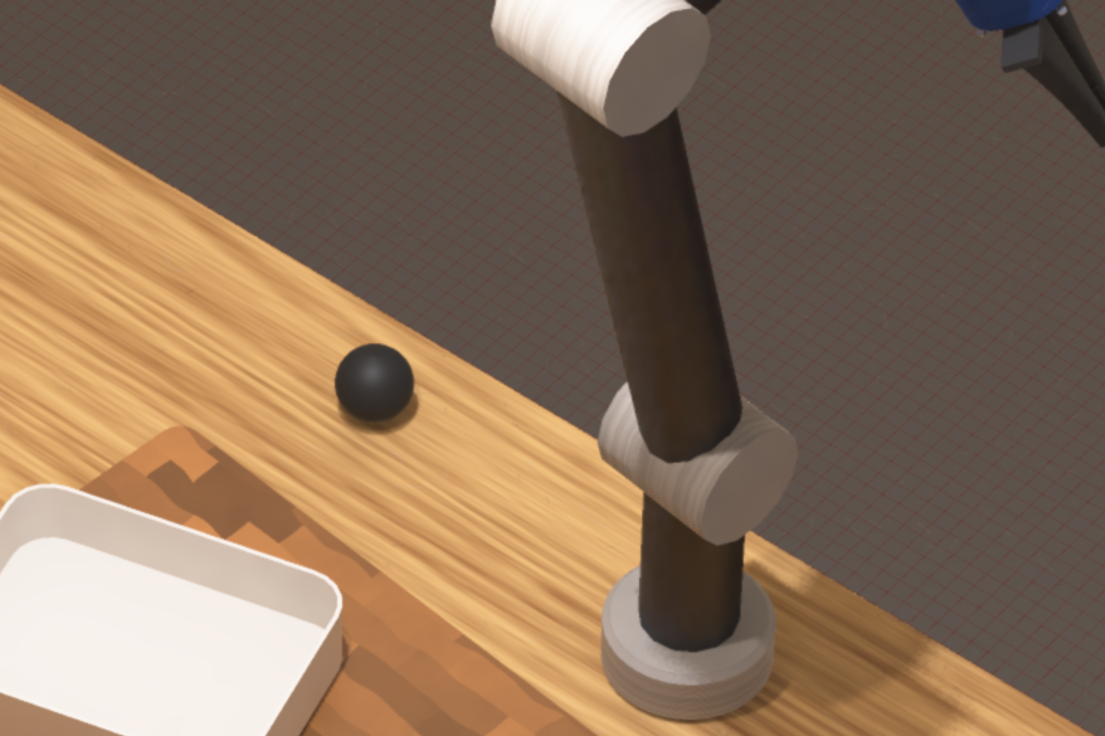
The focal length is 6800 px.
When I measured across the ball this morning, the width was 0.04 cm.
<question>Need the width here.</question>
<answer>I think there's been a mix-up: it looks like 0.04 m, not 0.04 cm.</answer>
